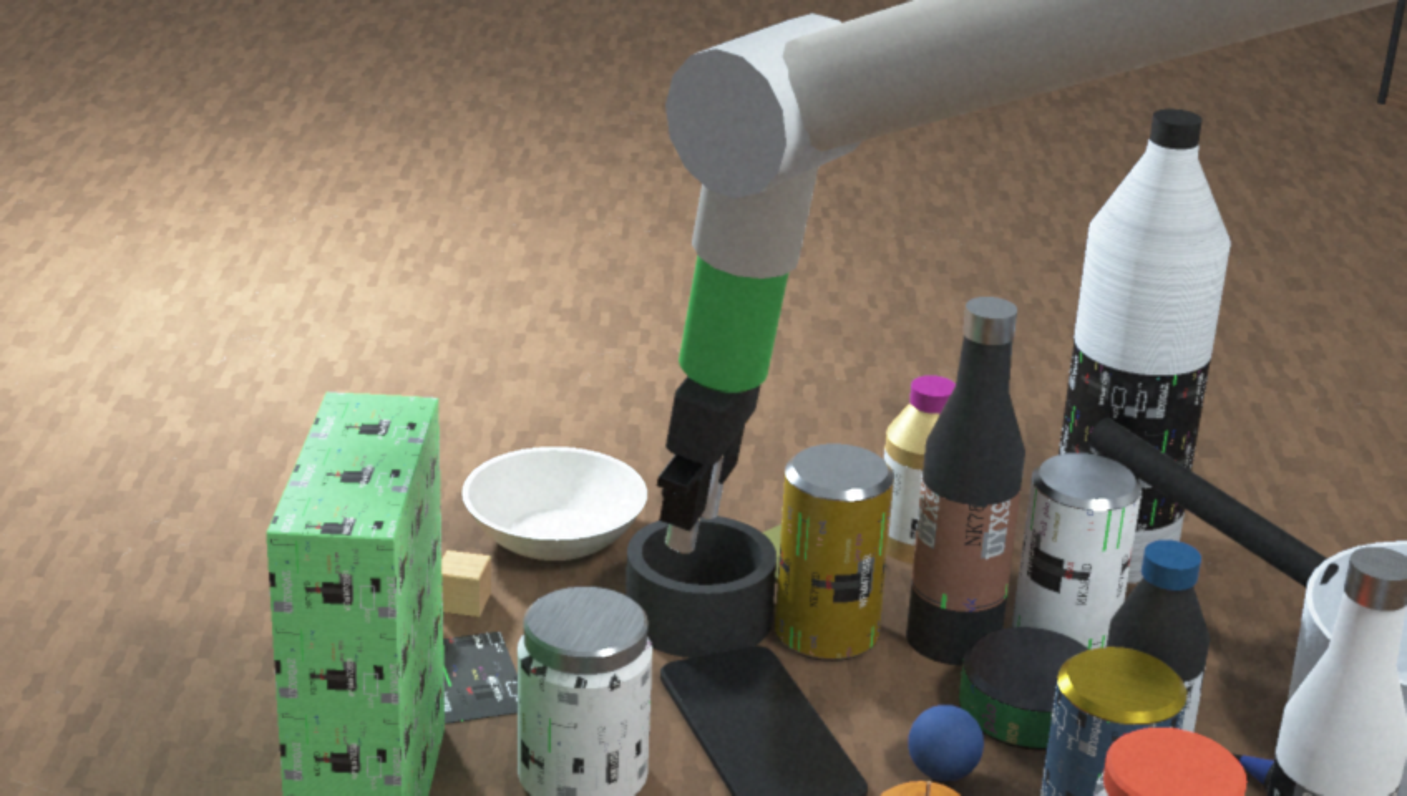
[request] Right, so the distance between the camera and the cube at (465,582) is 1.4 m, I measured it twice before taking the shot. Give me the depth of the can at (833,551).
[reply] The distance between the lens and the can at (833,551) is 1.34 m.
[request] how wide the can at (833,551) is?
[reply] The can at (833,551) has a width of 0.07 m.
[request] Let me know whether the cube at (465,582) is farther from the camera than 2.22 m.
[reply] no
